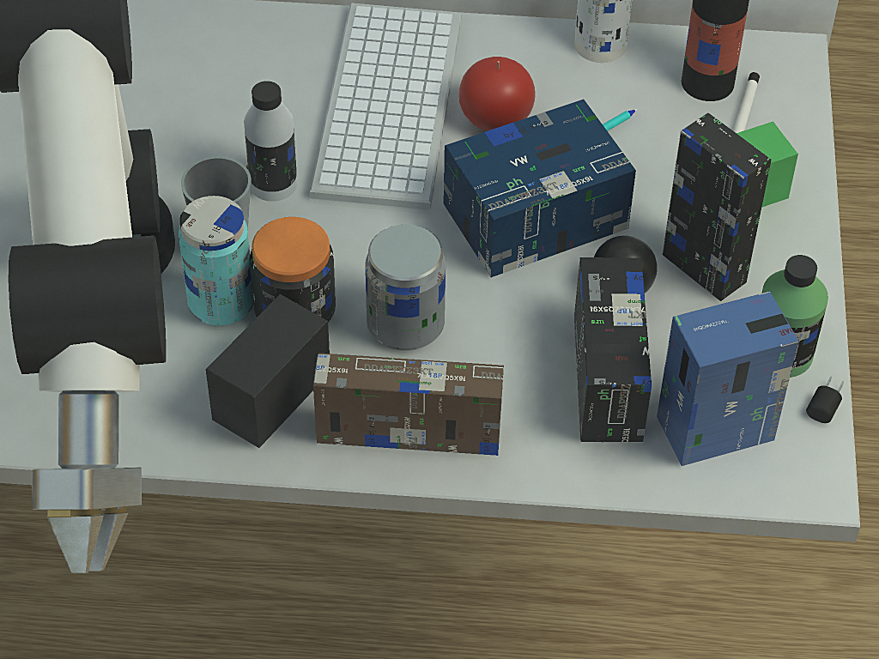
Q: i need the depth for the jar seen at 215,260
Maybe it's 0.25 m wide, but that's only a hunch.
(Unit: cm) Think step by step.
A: Real span ≈ 6.6 cm
Edge pixels: (182, 263), (248, 257)
Span in the image = √((248 - 182)² + (263 - 257)²) = 66 px
Focal length ≈ 2000 px
Distance from the camera = focal length × real span / span in the image = 2000 × 6.6 / 66 = 200.0 cm
